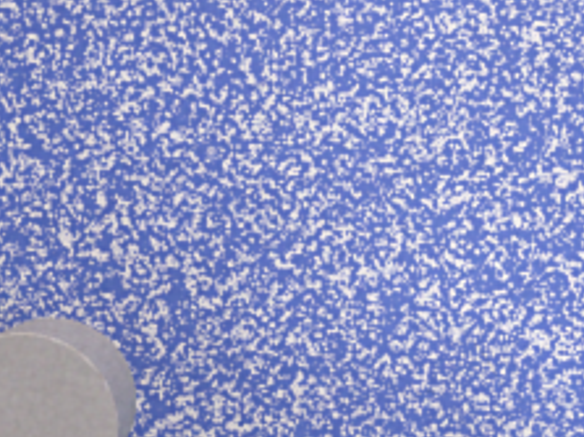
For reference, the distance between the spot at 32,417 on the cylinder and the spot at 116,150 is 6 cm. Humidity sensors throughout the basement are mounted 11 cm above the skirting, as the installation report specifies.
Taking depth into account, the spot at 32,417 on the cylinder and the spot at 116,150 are 6 cm apart.
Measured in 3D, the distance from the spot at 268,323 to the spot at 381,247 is 3 cm.
